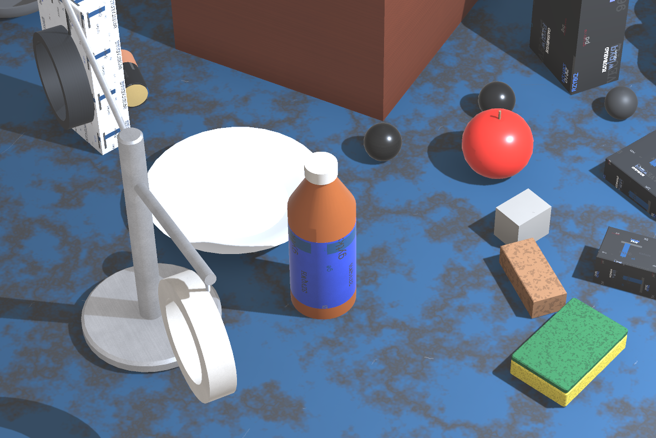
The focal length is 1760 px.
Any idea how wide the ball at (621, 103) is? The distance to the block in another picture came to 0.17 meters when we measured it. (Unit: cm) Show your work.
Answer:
Distance from the camera: about 185.7 cm
Endpoints: (604, 102), (637, 102)
Apparent span = 637 - 604 = 33 px
Physical span = distance from the camera * apparent span / focal length = 185.7 * 33 / 1760 = 3.5 cm
